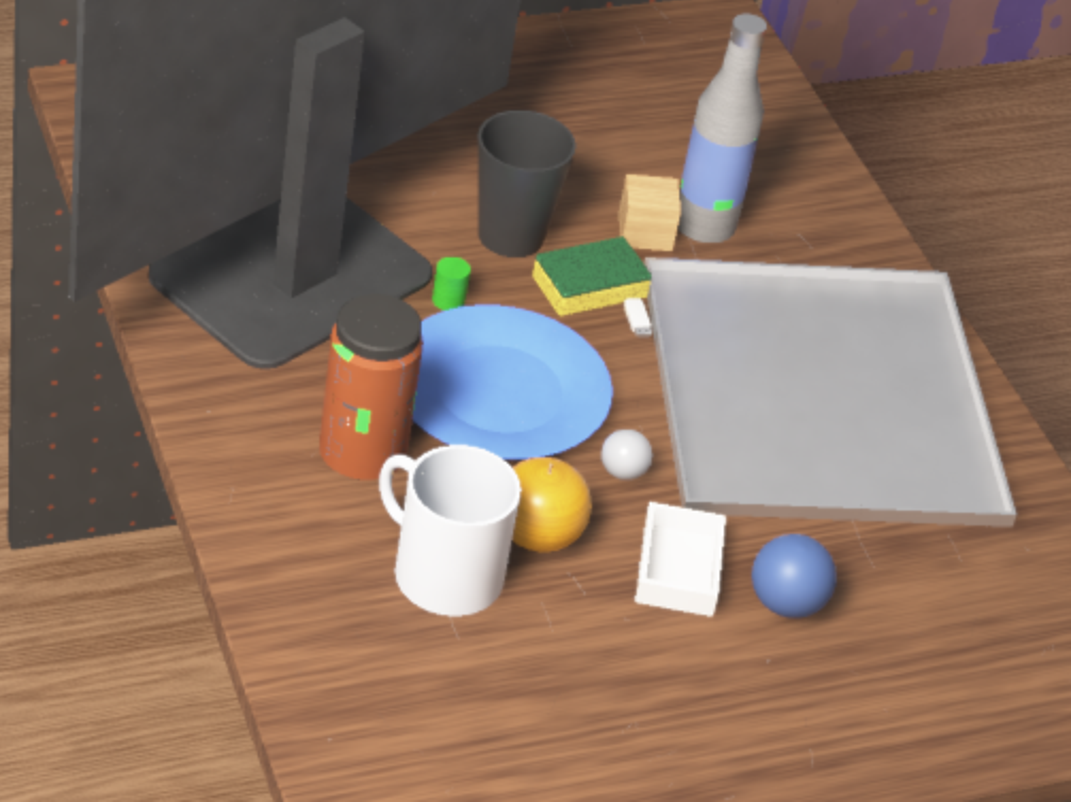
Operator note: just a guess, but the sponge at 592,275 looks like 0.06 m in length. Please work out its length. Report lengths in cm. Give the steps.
Distance from the camera ≈ 254.2 cm
Edge pixels: (540, 286), (644, 264)
Size in the image = √((644 - 540)² + (286 - 264)²) = 106 px
Focal length ≈ 2810 px
Real size = distance from the camera · size in the image / focal length = 254.2 · 106 / 2810 = 9.6 cm
